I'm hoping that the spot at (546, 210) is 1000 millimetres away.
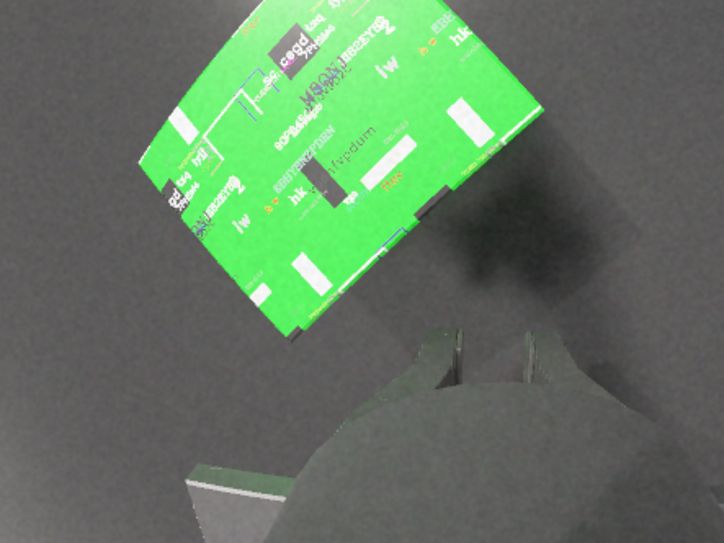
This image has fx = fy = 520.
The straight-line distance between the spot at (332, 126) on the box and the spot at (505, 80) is 41 millimetres.
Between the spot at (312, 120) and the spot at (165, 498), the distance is 259 millimetres.
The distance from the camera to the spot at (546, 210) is 175 millimetres.
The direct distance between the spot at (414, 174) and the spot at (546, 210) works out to 80 millimetres.
